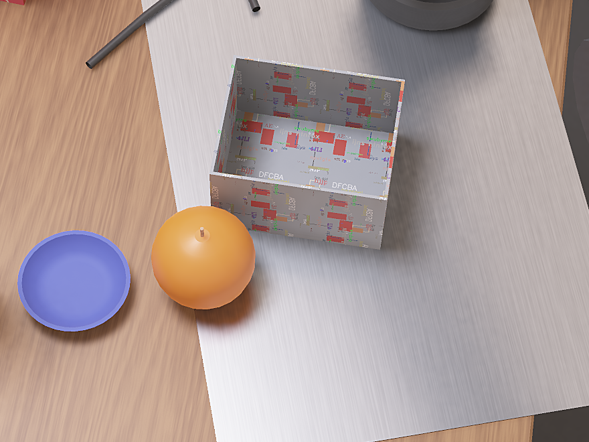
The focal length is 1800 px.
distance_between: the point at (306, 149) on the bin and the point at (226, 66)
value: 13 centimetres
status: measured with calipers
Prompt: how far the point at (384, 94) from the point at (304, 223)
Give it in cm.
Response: 15

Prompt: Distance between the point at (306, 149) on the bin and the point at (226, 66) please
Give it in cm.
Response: 13

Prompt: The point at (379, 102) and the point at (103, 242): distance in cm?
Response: 31

